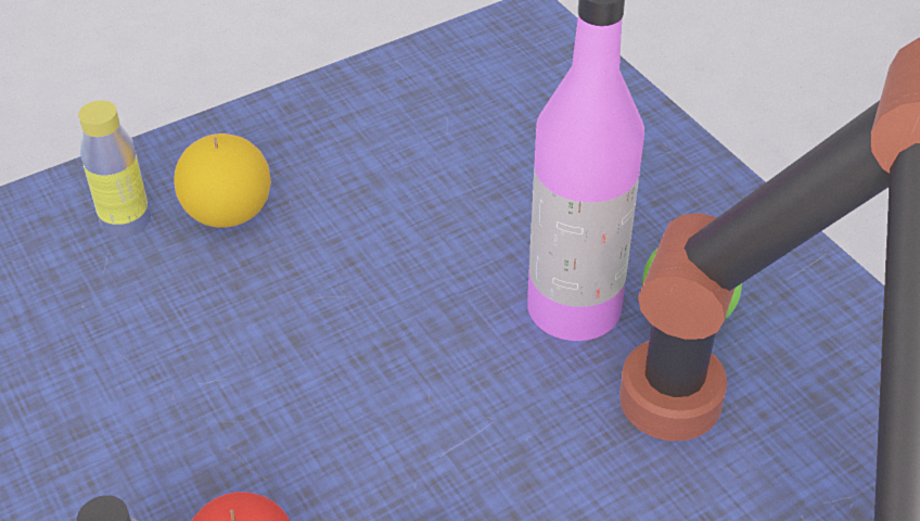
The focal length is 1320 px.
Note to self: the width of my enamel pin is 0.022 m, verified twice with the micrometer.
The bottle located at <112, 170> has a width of 0.041 m.
